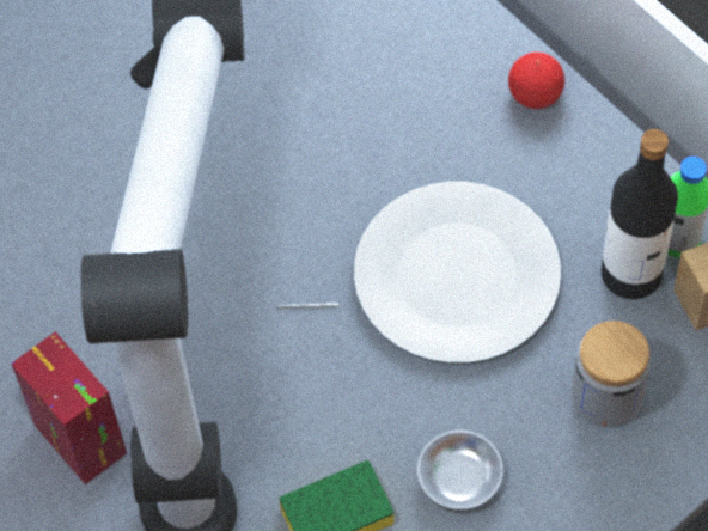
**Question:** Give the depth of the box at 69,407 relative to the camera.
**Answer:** approx. 2.34 m

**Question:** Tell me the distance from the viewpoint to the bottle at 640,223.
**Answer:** approx. 2.41 m

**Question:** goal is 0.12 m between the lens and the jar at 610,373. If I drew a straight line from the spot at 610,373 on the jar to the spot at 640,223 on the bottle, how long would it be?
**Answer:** approx. 0.18 m

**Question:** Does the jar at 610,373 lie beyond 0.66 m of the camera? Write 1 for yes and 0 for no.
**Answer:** 1

